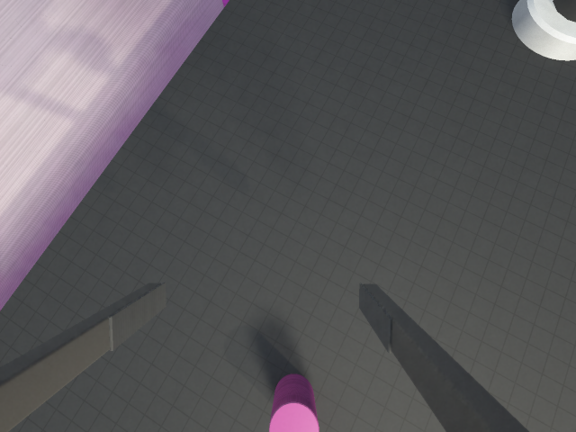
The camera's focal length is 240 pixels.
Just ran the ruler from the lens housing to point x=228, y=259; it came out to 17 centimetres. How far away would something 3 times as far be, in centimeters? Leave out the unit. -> 51
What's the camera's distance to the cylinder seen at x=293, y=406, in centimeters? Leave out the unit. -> 12
